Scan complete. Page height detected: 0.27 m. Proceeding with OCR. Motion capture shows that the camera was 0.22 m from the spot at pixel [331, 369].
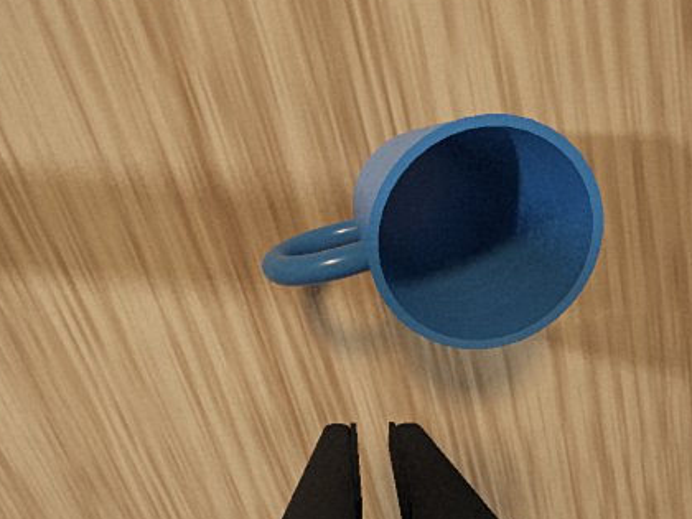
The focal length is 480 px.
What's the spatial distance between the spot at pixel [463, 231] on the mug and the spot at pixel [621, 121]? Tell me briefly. Straight line: 0.078 m.
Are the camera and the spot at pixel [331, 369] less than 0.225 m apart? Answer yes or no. yes
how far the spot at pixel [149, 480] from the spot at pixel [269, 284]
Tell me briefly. I get 0.12 m.
